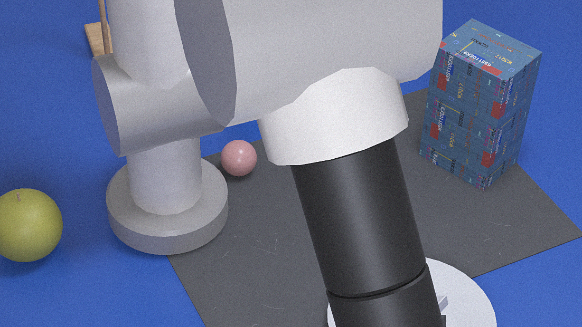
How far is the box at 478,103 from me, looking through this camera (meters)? 1.095 meters, roughly.
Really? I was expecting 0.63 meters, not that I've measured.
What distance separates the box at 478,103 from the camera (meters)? The depth is 1.095 meters.
